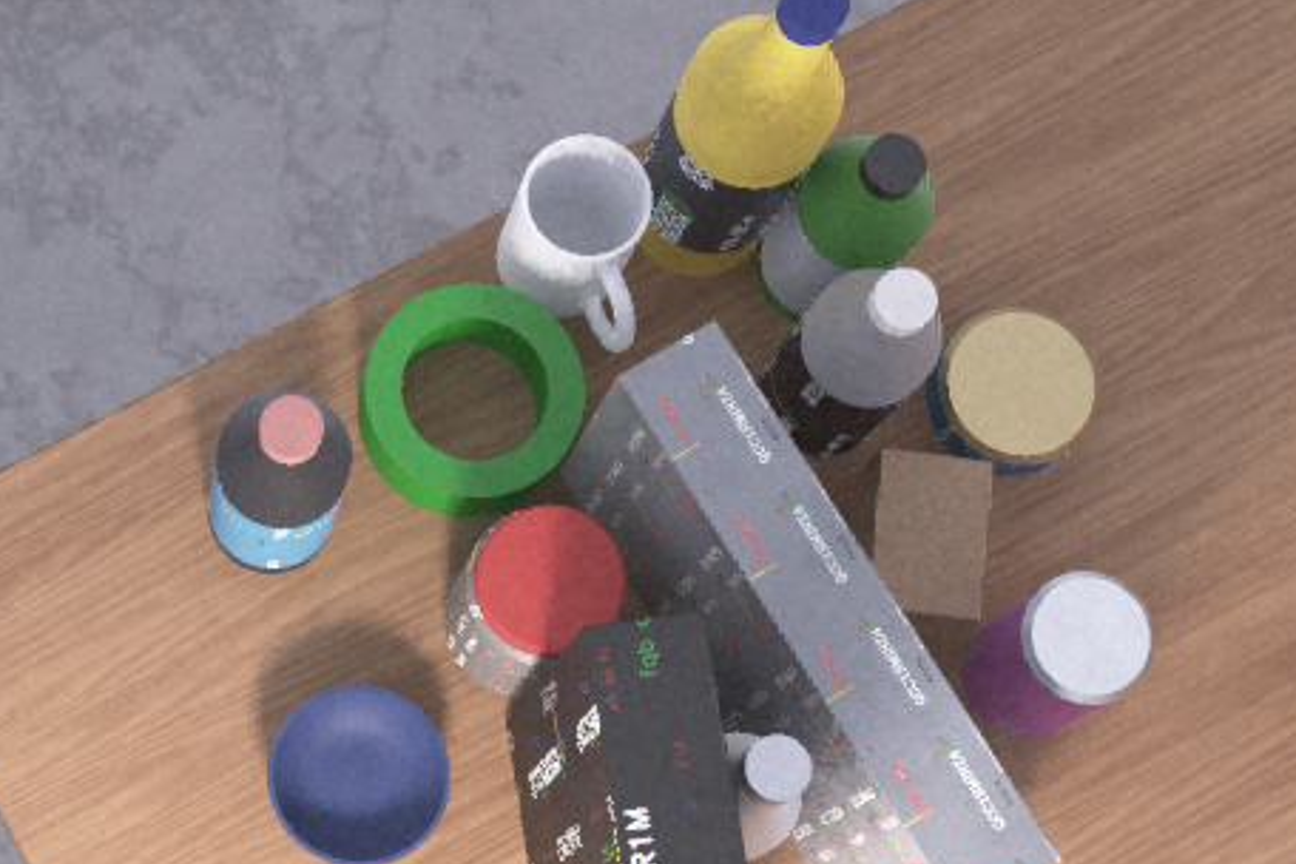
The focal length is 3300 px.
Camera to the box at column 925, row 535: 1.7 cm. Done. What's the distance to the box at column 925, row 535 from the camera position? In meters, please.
It looks closer to 1.67 metres, so I'd double-check that 1.7 cm.
